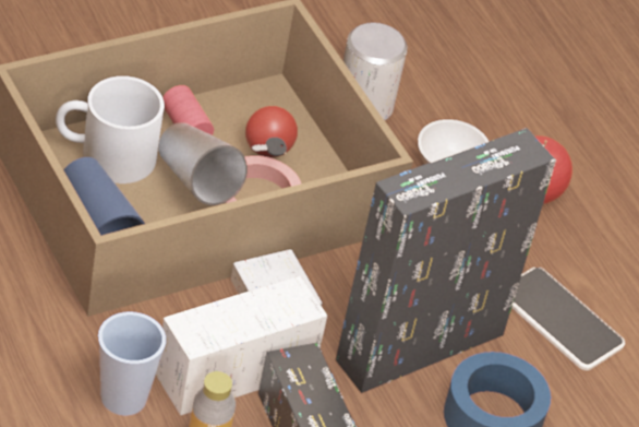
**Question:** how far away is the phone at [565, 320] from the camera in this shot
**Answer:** 2.84 m

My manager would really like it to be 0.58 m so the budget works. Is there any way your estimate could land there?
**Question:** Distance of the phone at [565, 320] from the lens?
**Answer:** 2.84 m

